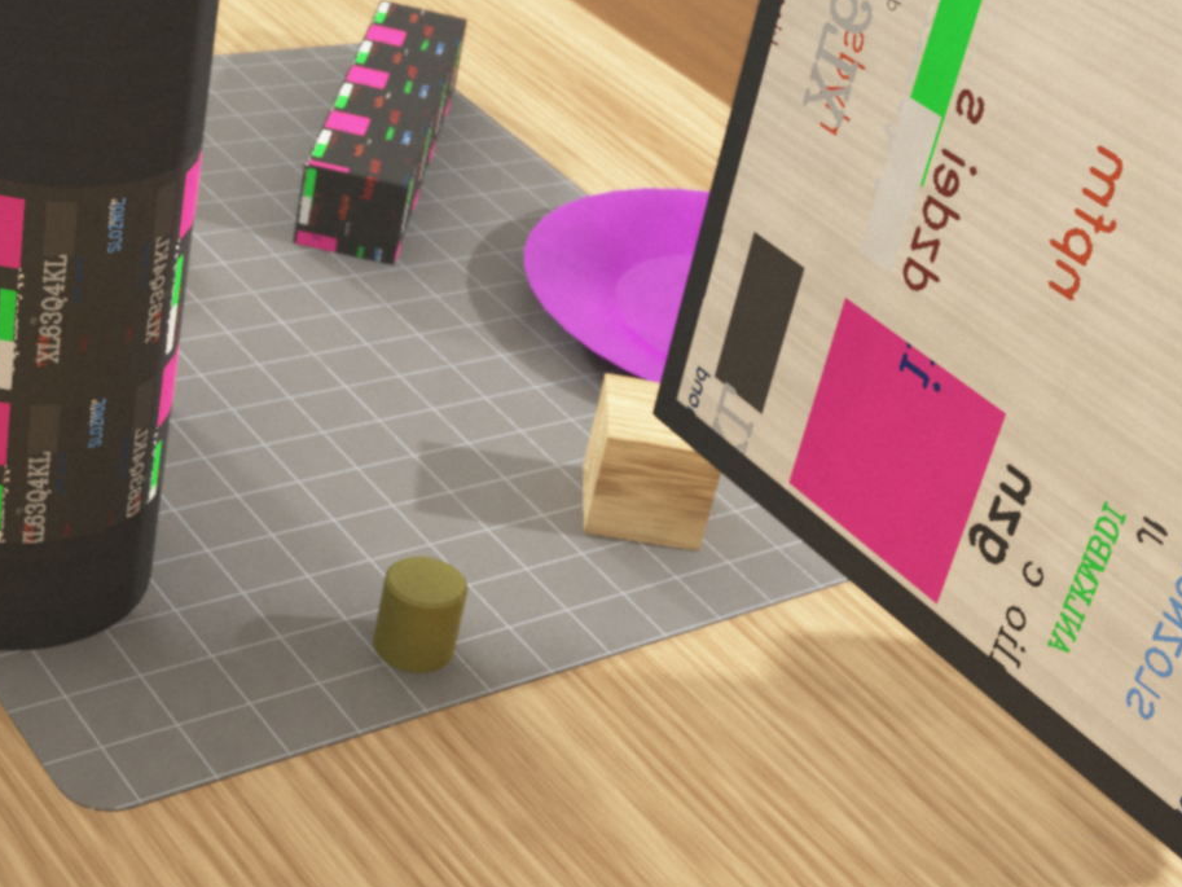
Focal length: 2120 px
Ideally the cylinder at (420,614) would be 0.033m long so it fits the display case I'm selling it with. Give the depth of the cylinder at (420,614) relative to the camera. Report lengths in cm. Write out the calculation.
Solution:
Physical span: about 3.5 cm
Edge pixels: (408, 671), (431, 558)
Apparent span = sqrt((431 - 408)^2 + (671 - 558)^2) = 115 px
Distance = focal length * physical span / apparent span = 2120 * 3.5 / 115 = 64.5 cm
